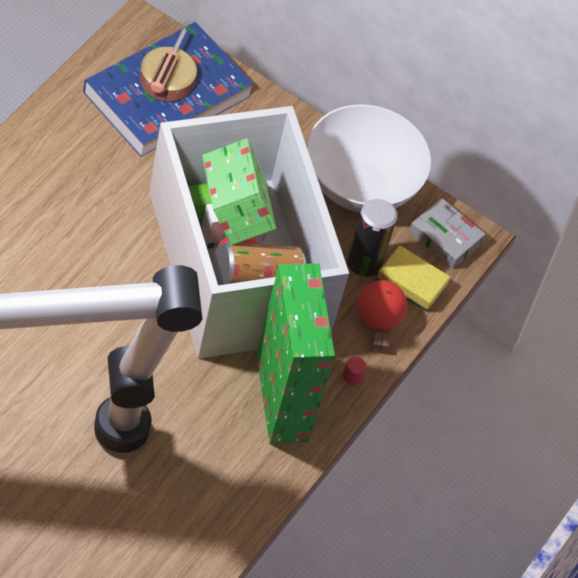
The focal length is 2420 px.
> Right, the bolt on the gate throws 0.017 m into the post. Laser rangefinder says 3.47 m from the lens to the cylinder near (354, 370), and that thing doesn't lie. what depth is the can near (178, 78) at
3.68 m.
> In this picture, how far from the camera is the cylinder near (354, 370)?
3.47 m.
